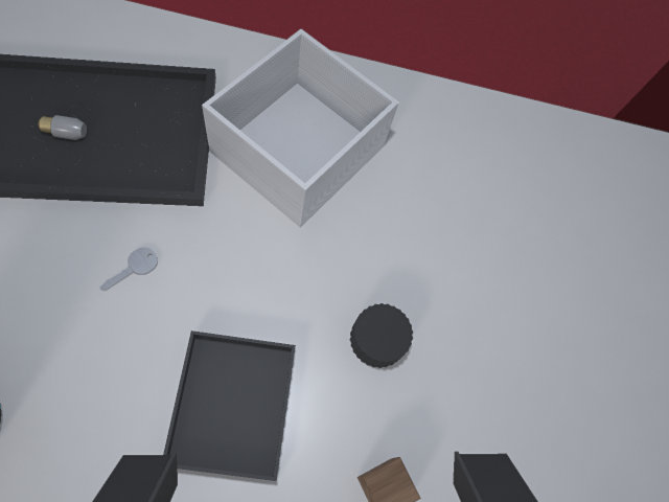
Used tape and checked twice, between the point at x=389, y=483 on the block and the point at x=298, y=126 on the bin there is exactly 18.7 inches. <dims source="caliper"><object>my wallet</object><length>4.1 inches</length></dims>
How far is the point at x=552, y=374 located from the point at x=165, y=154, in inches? 22.4 inches
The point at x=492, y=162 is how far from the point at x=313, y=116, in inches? 10.5 inches
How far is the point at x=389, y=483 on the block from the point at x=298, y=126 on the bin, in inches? 18.7 inches
